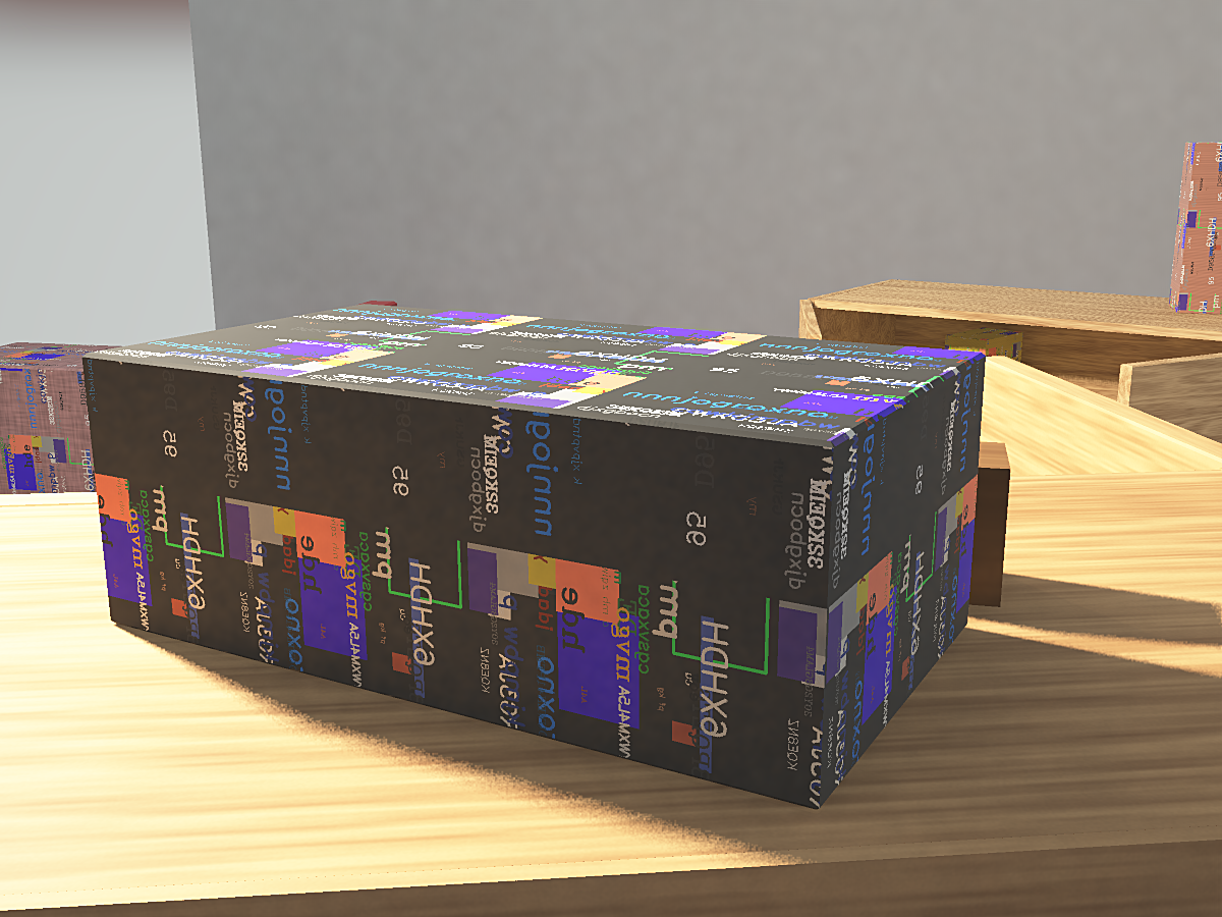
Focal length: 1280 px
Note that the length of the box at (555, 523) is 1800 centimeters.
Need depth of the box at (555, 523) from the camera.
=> 22.1 centimeters or so.
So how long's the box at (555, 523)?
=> I think there's been a mix-up: it looks like 19.1 centimeters, not 1800 centimeters.
